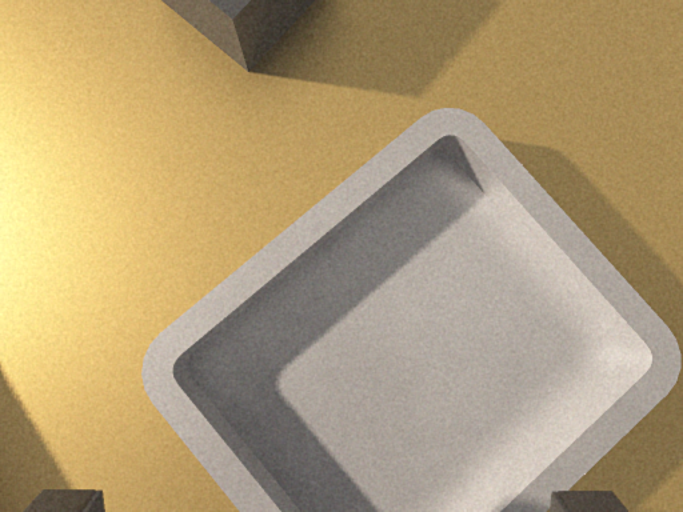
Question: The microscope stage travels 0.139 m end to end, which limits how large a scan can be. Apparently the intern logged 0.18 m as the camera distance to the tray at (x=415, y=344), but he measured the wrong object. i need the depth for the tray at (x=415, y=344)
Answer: 0.15 m

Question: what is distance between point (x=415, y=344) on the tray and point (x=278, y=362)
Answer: 0.04 m

